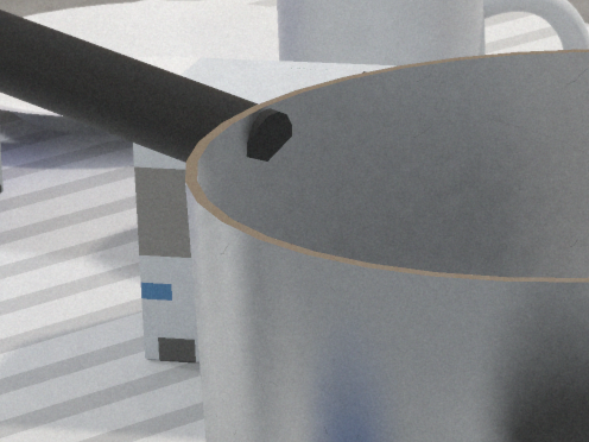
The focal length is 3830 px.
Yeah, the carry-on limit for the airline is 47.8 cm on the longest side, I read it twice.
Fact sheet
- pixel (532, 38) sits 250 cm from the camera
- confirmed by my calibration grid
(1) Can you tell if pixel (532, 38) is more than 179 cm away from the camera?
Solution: Yep
